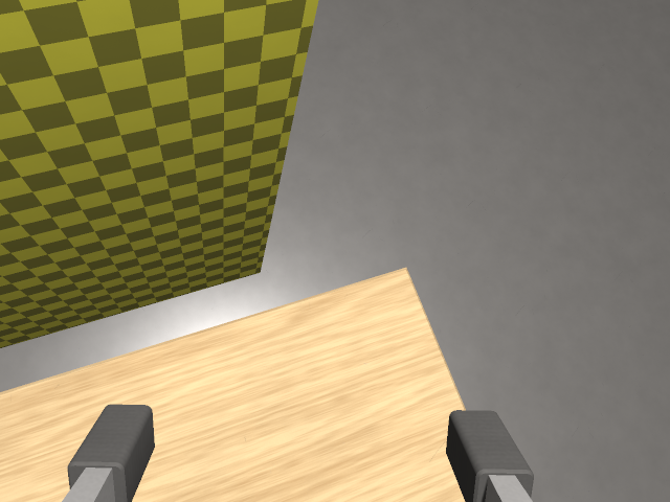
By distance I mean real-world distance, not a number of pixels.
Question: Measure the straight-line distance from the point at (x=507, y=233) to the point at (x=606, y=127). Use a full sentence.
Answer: Measured in 3D, the distance from the point at (x=507, y=233) to the point at (x=606, y=127) is 432mm.

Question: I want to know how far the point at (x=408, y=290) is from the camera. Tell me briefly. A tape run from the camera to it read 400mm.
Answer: The point at (x=408, y=290) sits 400mm from the camera.

